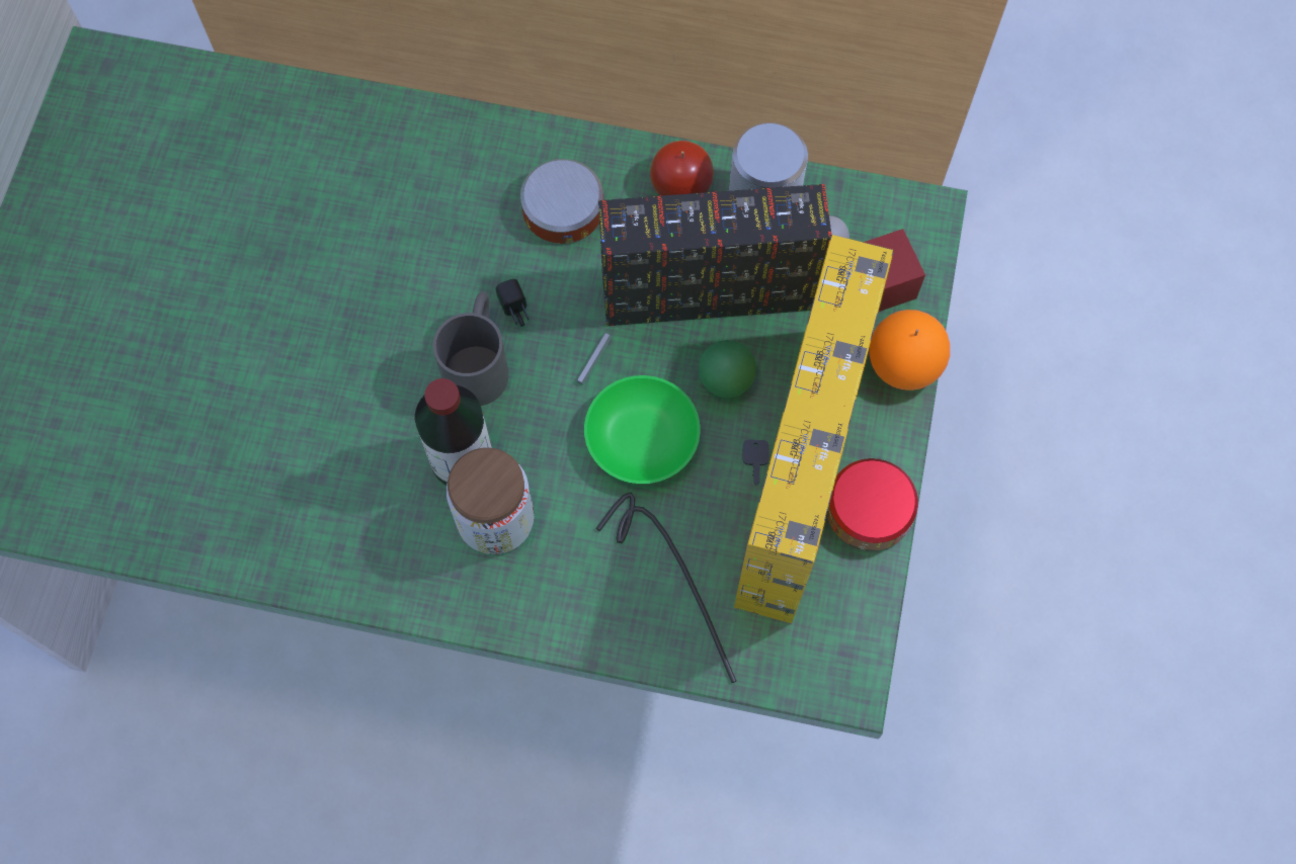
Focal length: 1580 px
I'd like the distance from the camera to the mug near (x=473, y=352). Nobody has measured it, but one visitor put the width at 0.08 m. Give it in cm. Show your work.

Real size ≈ 6.9 cm
Edges: (437, 363), (502, 342)
Size in pixels = √((502 - 437)² + (363 - 342)²) = 68 px
Depth = focal length × real size / size in pixels = 1580 × 6.9 / 68 = 160.3 cm
